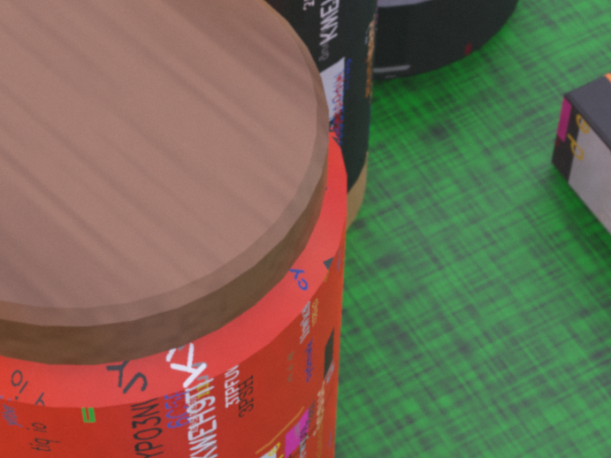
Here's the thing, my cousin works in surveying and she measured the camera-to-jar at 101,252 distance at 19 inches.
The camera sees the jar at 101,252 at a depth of 19 inches.
